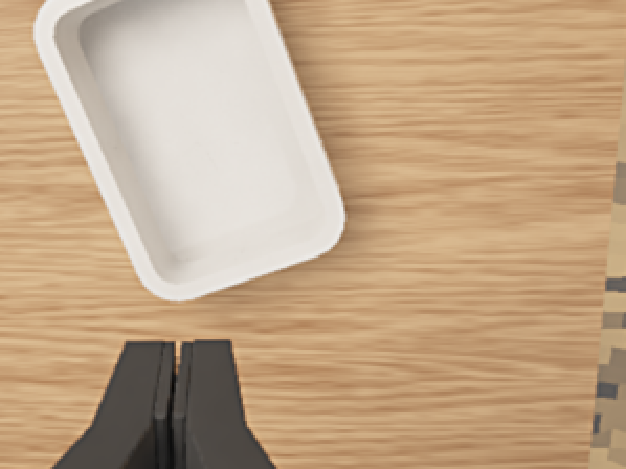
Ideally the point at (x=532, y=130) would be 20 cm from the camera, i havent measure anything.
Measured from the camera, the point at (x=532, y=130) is 27.1 cm away.
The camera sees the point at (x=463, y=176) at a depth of 27.7 cm.
